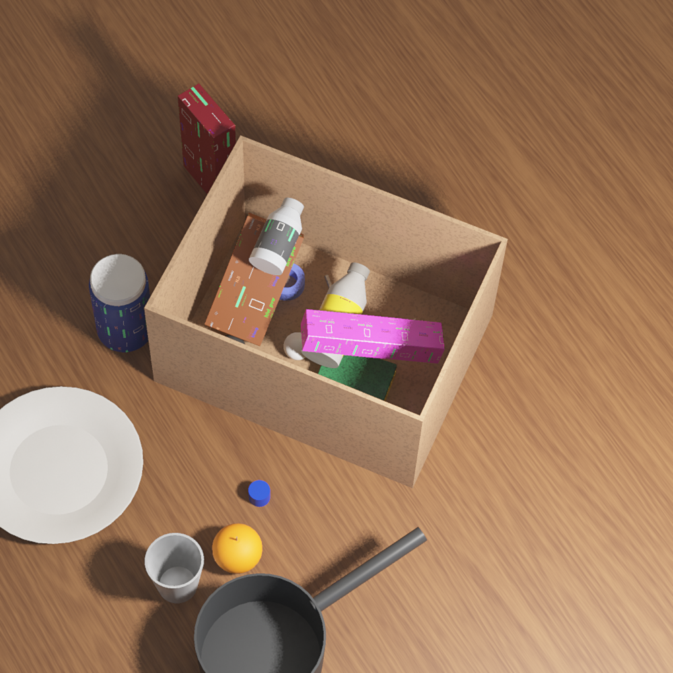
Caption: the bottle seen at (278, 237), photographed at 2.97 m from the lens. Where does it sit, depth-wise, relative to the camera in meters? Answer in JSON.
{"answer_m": 2.97}
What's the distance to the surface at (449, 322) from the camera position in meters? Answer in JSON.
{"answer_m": 3.14}
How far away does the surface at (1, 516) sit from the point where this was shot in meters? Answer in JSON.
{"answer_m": 2.94}
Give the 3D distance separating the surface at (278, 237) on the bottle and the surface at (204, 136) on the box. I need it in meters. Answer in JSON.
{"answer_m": 0.23}
